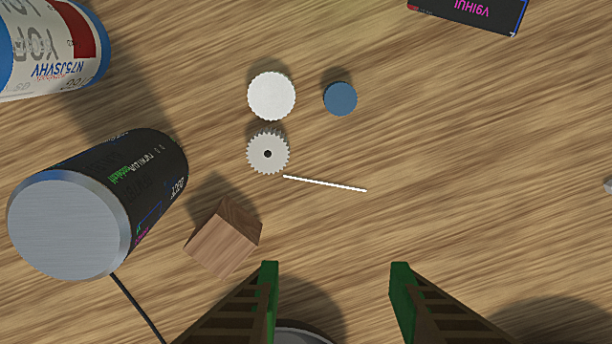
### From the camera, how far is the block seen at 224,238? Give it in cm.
29.8

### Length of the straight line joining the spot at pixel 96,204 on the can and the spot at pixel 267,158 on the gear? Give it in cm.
12.9

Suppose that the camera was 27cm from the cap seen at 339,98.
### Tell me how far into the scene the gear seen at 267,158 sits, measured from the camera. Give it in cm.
28

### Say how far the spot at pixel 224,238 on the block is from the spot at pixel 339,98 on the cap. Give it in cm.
12.6

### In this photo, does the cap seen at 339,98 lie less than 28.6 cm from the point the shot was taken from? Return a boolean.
True

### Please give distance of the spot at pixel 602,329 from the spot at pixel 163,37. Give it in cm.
43.5

